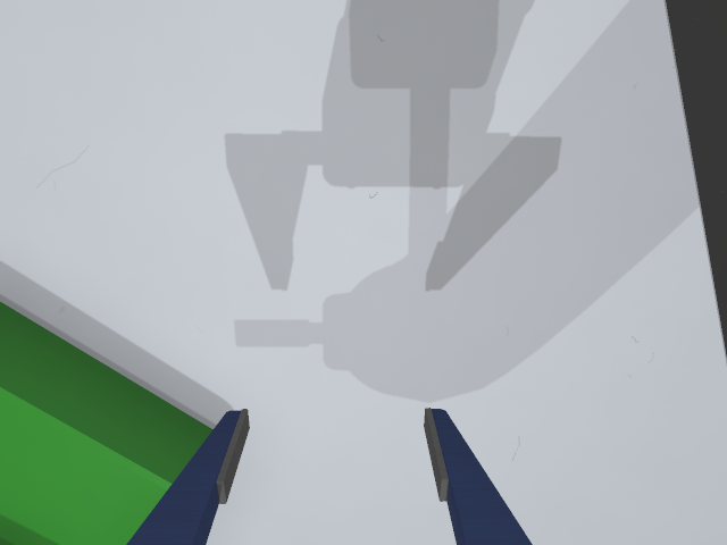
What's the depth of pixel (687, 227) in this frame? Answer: 20.5 cm
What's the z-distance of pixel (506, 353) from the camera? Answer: 22.2 cm
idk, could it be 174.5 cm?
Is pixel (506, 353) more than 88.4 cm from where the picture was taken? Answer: nope
